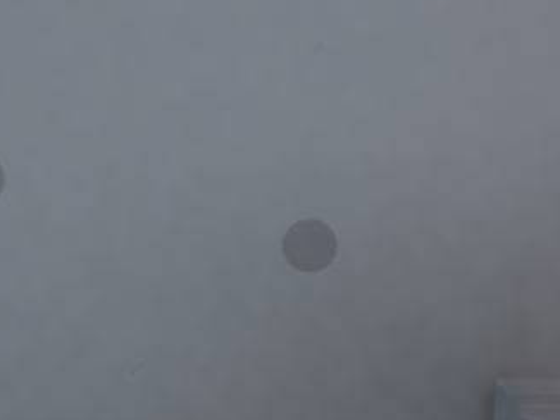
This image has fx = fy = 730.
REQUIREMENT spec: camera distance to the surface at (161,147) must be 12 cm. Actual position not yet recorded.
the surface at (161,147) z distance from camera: 10 cm
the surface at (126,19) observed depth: 9 cm
